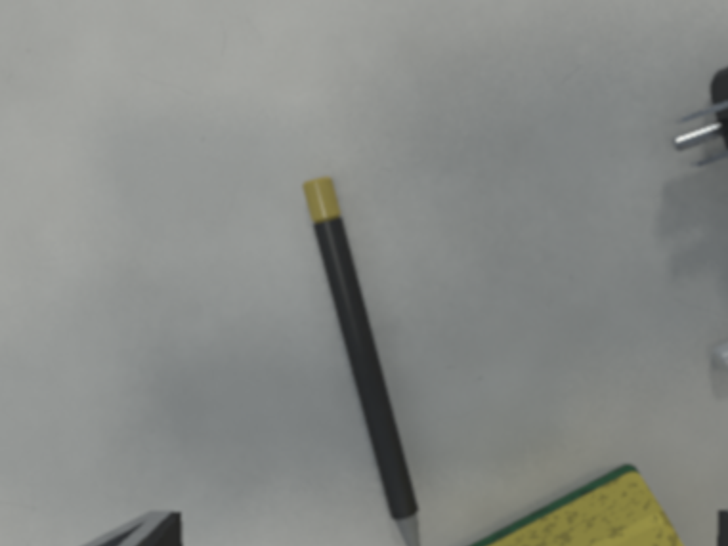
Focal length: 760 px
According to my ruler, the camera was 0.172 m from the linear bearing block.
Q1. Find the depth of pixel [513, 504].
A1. 0.242 m.

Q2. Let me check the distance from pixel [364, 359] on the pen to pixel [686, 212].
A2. 0.108 m.

